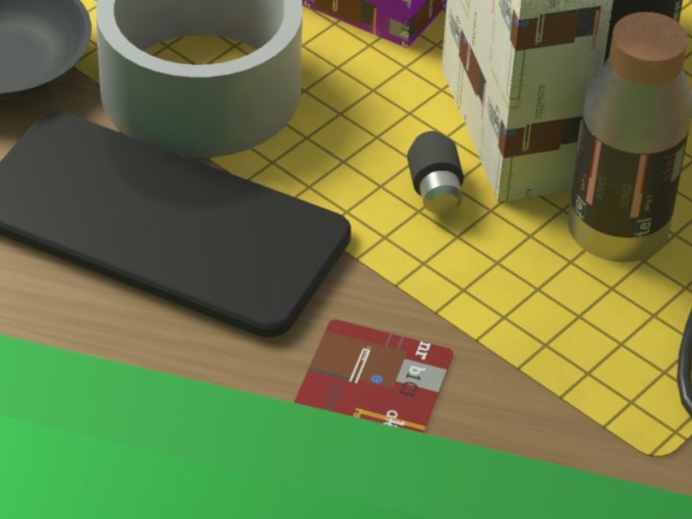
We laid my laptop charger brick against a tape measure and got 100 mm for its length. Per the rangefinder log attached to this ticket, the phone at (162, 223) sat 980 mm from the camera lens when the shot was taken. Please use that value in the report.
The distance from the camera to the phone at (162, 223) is 980 mm.
